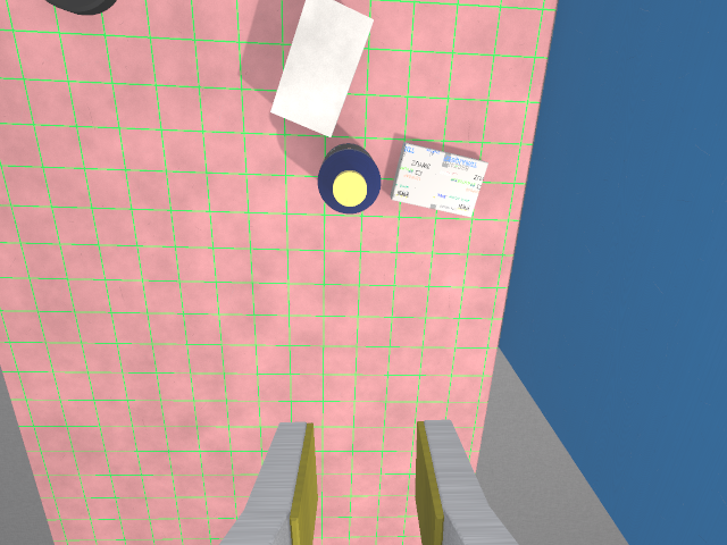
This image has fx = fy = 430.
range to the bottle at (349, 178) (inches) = 14.5
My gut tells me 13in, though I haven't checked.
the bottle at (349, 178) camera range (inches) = 14.5
